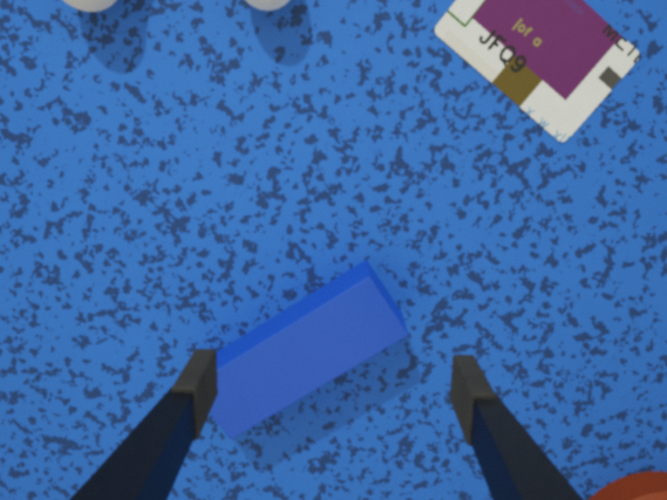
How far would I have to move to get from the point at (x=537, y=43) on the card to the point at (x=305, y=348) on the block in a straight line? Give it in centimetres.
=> Approx. 18.4 centimetres
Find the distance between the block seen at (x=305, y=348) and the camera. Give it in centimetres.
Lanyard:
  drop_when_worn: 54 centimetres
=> Approx. 26.7 centimetres
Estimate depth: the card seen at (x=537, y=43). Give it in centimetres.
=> Approx. 25.8 centimetres
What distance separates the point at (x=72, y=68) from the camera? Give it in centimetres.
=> Approx. 26.5 centimetres
